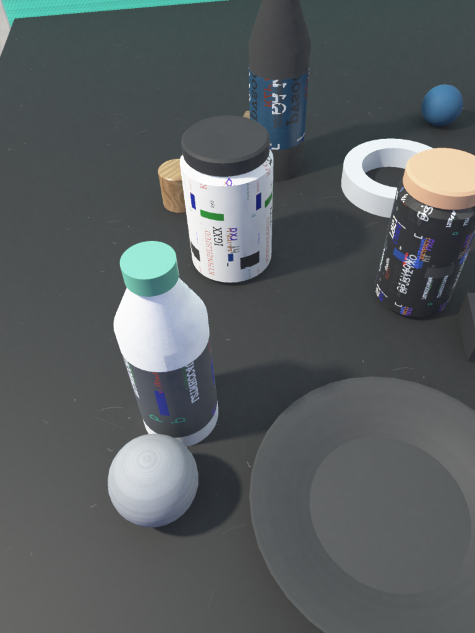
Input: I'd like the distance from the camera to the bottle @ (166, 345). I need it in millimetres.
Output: about 297 mm
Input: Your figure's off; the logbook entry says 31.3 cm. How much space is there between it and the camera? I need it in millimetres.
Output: 313 mm
